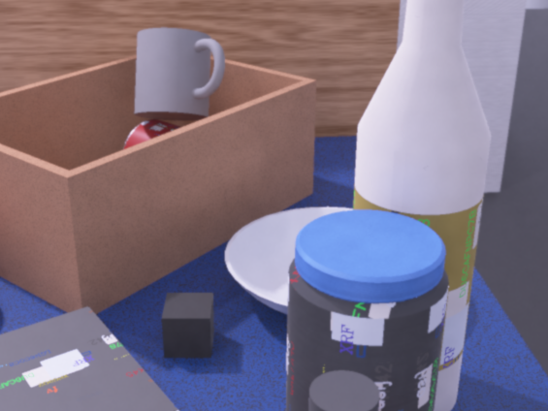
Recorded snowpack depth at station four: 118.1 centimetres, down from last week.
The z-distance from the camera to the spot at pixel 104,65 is 82.4 centimetres.
